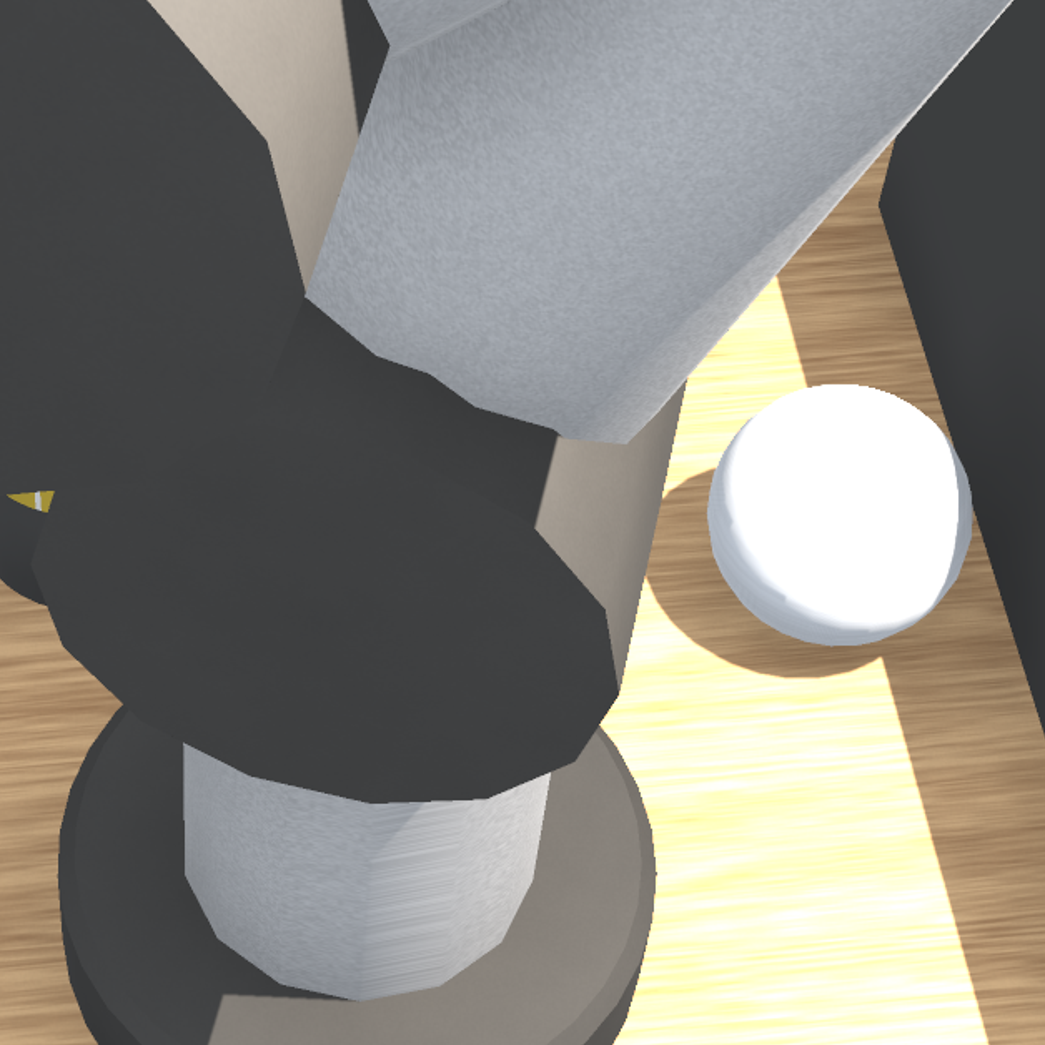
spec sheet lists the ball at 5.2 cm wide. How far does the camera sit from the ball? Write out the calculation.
Physical size: about 5.2 cm, as given
Edges: (708, 515), (972, 515)
Size in the image = 972 - 708 = 264 px
Focal length: about 2850 px
Depth = focal length * physical size / size in the image = 2850 * 5.2 / 264 = 56.1 cm
